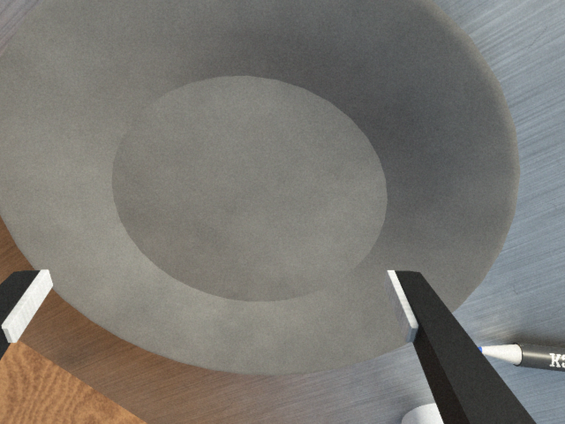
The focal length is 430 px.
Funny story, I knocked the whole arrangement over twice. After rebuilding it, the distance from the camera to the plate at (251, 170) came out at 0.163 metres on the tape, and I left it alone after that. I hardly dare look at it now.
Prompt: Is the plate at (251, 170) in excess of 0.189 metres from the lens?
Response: Nope.

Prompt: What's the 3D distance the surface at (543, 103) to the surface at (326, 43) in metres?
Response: 0.077 metres.

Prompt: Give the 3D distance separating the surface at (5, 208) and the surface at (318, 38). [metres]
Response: 0.134 metres.

